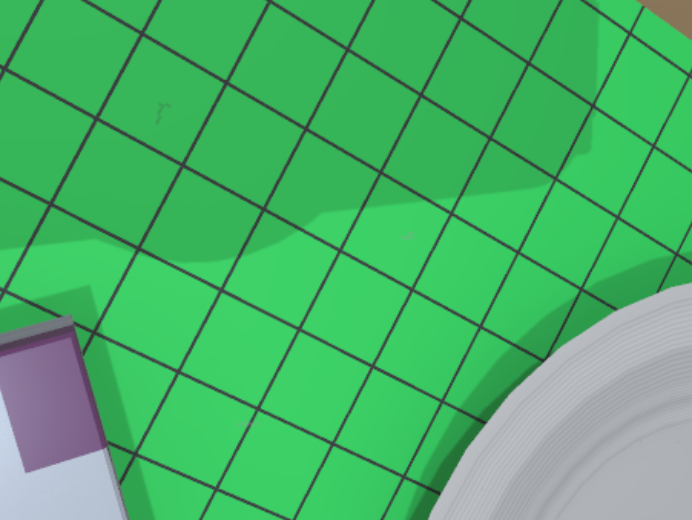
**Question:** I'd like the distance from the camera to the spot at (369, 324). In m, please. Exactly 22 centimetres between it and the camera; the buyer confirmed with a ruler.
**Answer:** 0.22 m

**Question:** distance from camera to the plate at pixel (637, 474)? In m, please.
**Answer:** About 0.242 m

